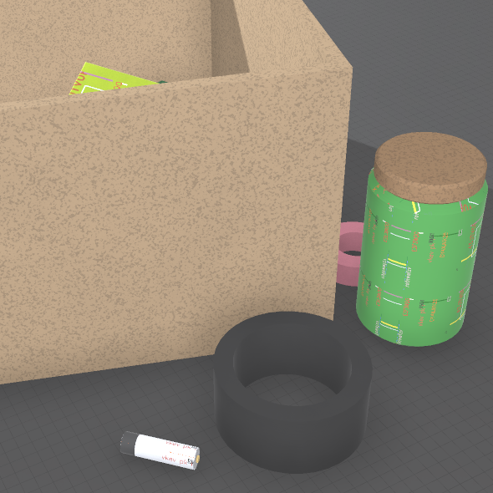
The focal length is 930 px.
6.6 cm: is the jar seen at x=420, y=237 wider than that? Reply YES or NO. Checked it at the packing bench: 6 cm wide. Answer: NO
